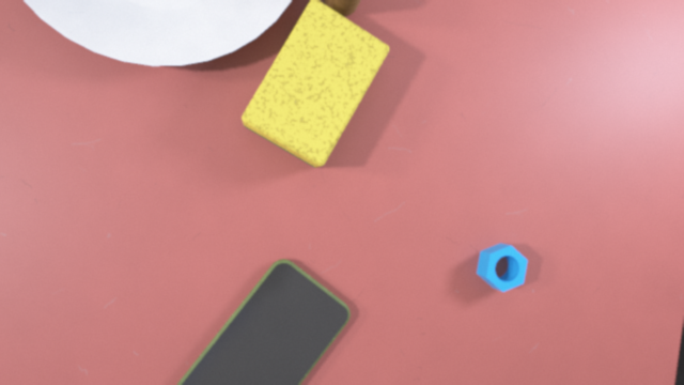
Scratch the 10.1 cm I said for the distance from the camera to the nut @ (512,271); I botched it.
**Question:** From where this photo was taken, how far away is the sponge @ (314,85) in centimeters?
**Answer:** 32.1 cm

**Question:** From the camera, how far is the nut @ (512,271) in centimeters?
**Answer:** 37.3 cm

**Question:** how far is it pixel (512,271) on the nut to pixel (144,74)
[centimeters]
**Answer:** 31.8 cm

